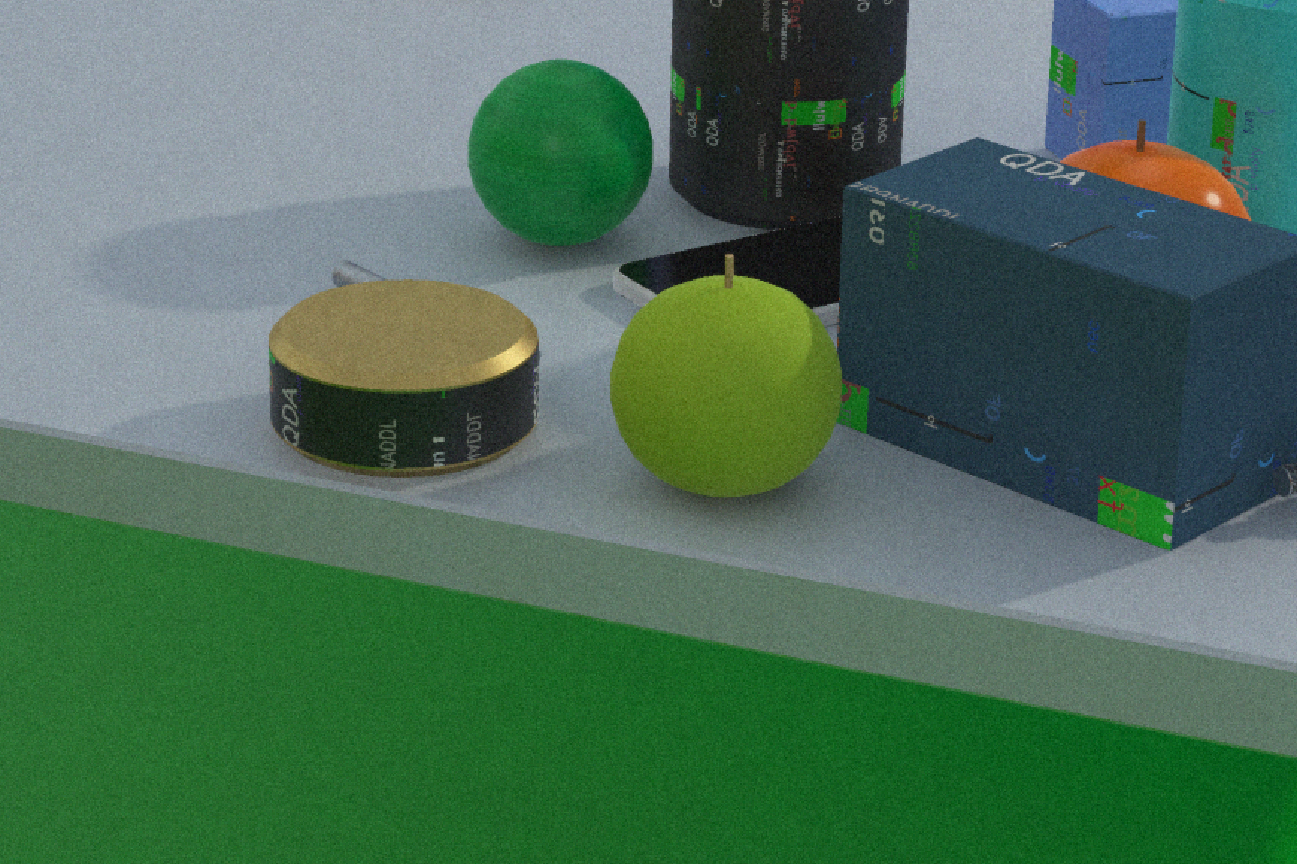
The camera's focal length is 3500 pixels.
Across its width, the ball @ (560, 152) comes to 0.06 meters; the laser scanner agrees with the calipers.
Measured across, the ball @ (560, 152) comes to 0.06 meters.
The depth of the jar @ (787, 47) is 1.14 meters.
